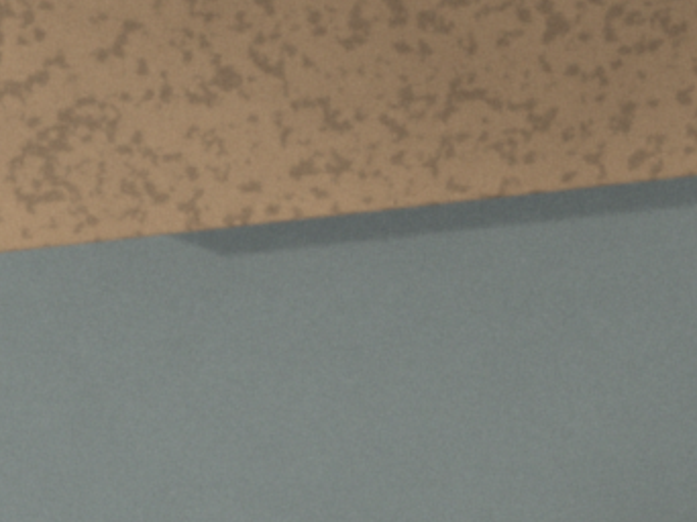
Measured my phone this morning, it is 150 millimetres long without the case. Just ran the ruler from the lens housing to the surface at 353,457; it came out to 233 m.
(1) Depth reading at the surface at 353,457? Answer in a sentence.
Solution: That 233 m doesn't fit this picture. I'd estimate 233 millimetres.
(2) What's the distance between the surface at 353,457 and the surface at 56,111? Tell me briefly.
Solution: About 111 millimetres.
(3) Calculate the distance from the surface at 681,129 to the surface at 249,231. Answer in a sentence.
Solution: I'd say 80 millimetres.
